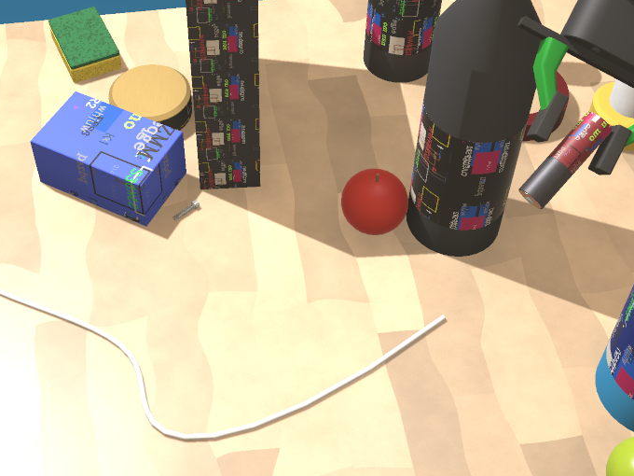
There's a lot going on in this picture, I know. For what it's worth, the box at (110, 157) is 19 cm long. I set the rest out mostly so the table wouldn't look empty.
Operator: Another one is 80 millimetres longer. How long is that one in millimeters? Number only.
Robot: 270
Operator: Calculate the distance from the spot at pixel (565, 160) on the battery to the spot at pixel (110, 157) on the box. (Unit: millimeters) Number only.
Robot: 635
